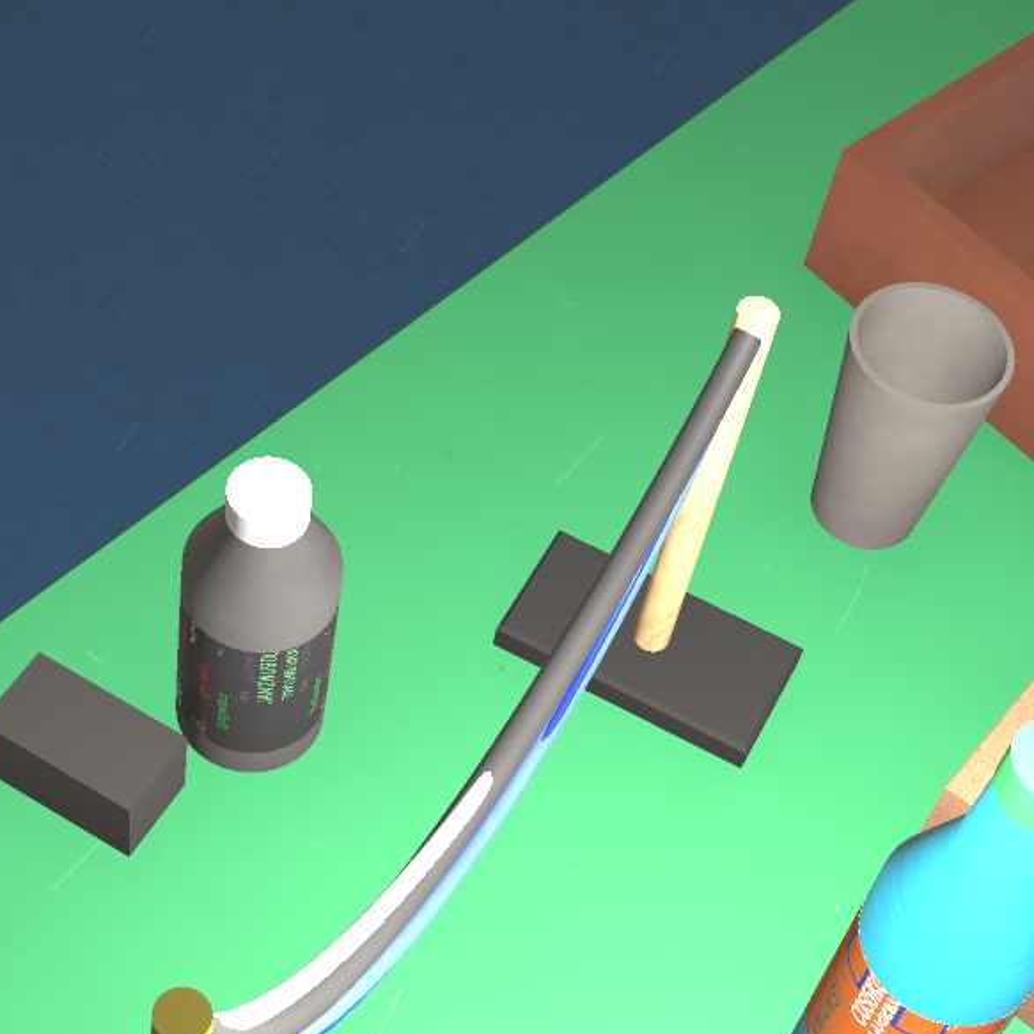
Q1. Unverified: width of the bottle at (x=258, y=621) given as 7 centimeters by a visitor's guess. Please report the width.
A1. I'd say 6 centimeters.

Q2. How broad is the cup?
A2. 6 centimeters, roughly.

